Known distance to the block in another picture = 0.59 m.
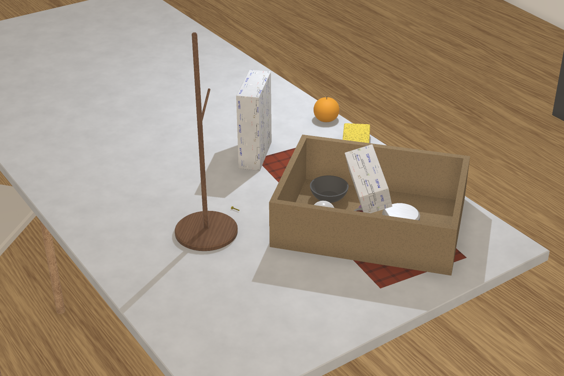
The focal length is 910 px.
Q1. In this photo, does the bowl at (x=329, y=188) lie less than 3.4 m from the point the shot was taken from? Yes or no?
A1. yes

